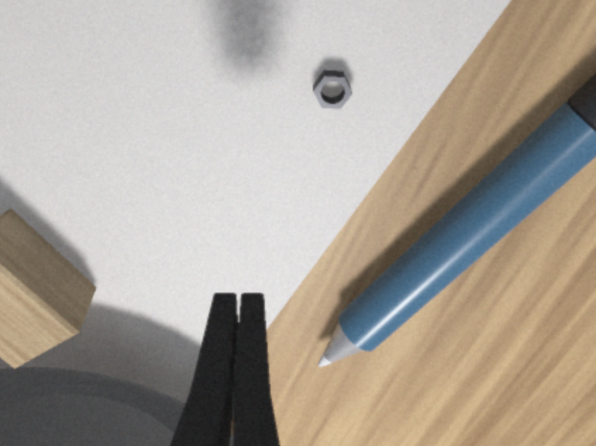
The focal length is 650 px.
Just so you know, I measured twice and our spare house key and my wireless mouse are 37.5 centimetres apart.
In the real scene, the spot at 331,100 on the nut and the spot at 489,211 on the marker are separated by 5.8 centimetres, point to point.
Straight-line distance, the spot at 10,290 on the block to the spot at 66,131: 5.2 centimetres.
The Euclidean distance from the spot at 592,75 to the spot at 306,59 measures 8.2 centimetres.
